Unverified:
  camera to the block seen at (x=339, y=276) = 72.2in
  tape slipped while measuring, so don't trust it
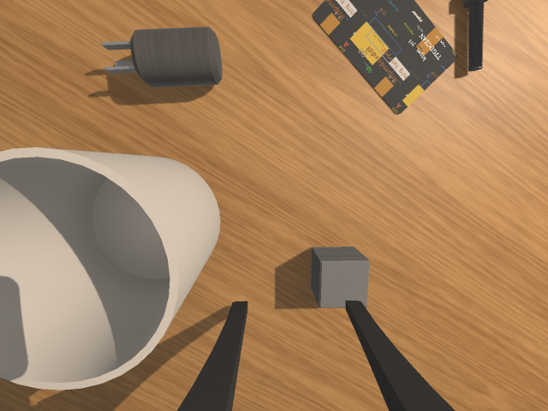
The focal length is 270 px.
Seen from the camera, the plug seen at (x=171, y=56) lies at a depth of 5.7in.
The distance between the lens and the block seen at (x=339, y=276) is 6.6in.
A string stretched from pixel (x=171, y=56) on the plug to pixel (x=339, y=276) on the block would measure 6.2in.
